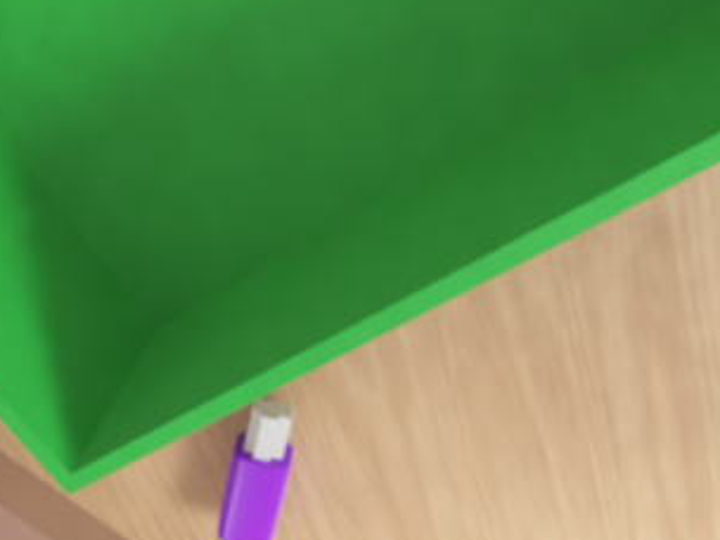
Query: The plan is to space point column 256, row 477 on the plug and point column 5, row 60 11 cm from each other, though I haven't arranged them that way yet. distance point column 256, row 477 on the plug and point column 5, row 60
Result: 13.2 cm
